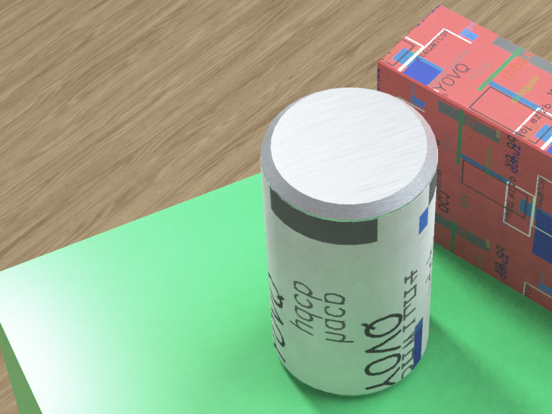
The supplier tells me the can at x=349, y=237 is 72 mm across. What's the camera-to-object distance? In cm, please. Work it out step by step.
Actual size = 7.2 cm (as stated)
Edge pixels: (266, 241), (433, 241)
Size in pixels = 433 - 266 = 167 px
Focal length ≈ 1710 px
Distance = focal length · actual size / size in pixels = 1710 · 7.2 / 167 = 73.7 cm
